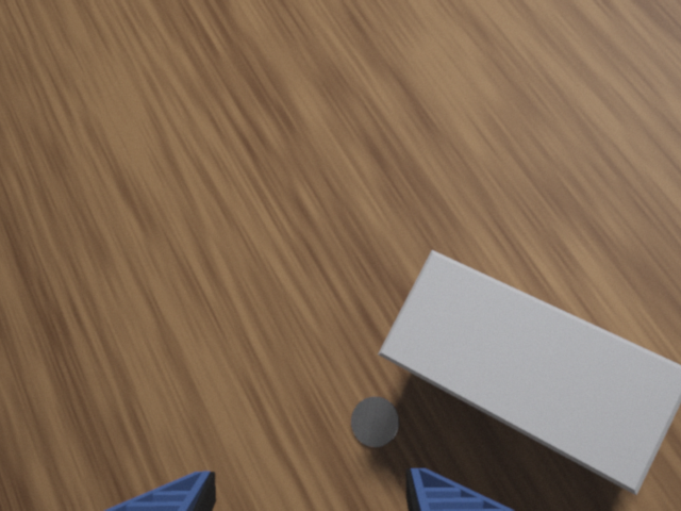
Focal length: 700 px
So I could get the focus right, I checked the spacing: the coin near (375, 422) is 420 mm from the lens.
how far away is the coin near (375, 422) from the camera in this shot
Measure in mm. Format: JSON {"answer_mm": 420}
